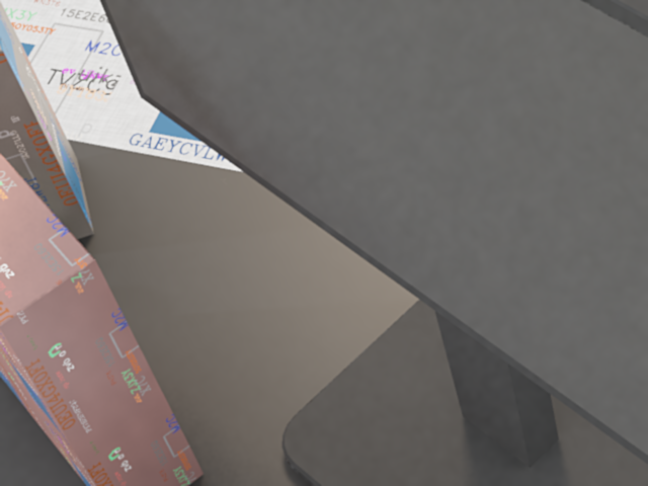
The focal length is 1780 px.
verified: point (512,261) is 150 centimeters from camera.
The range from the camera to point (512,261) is 150 centimeters.
